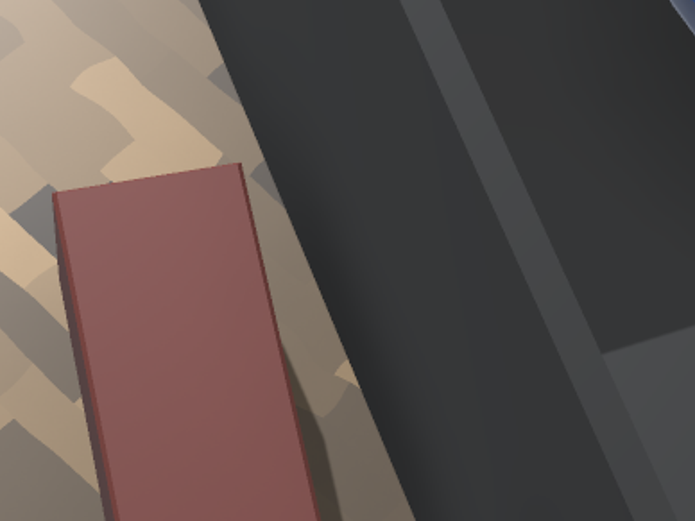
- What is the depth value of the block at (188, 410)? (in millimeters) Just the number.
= 861
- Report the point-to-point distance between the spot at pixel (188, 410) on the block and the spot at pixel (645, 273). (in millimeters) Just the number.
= 123
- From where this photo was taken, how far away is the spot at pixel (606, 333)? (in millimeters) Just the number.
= 914
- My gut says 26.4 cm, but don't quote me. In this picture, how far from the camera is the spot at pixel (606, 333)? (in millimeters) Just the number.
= 914
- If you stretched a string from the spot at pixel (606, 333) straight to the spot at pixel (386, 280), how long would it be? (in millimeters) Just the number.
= 85
